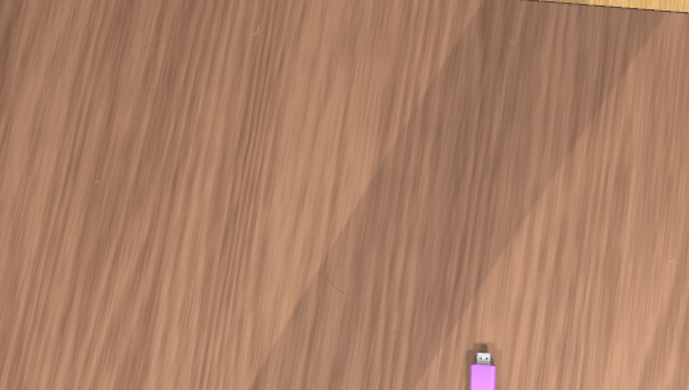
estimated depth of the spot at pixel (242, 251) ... 49 cm
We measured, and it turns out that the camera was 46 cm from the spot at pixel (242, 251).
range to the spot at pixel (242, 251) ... 46 cm
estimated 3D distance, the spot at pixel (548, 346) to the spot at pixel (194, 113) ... 27 cm
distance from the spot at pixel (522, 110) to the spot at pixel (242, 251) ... 19 cm
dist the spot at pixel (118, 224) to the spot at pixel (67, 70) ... 11 cm
